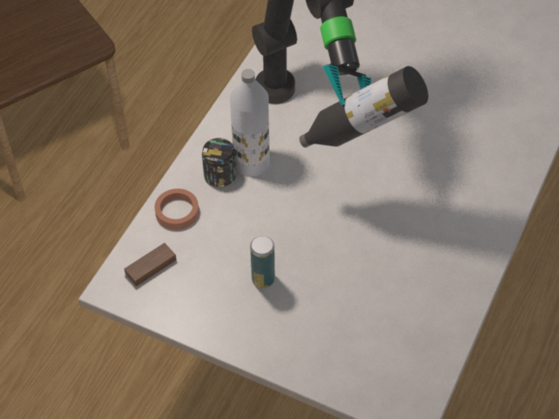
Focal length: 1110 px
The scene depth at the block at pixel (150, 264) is 8.2 feet.
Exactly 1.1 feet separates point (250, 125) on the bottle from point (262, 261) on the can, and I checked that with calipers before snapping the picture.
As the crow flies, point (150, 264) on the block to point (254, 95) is 1.5 feet.
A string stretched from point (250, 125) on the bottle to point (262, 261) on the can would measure 1.1 feet.
